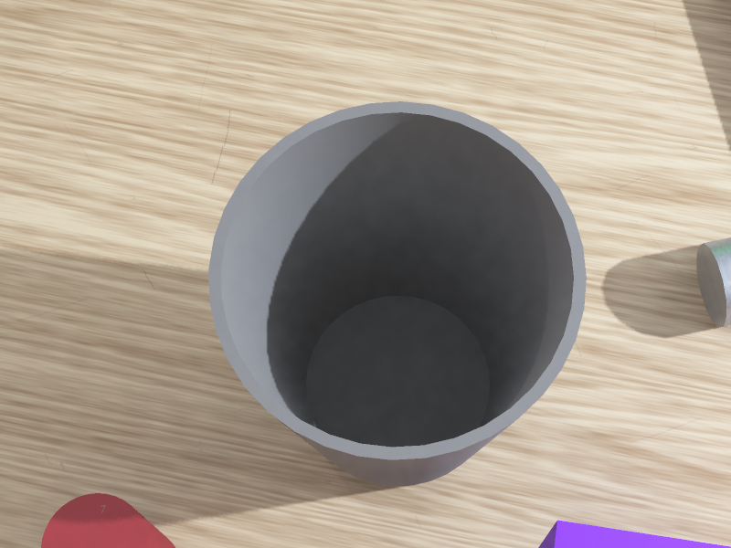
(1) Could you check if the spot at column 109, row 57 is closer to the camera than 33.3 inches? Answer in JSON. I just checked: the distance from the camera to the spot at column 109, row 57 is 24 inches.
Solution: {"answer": true}
